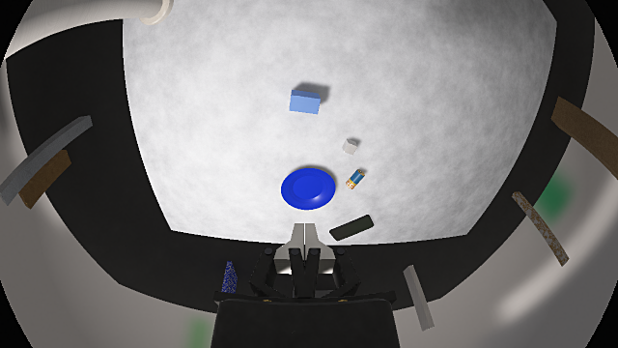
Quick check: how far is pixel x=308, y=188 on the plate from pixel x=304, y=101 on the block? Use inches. 9.9 inches
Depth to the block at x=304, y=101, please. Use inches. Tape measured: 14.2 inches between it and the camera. 14.2 inches
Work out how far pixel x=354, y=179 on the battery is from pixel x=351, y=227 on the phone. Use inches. 8.5 inches
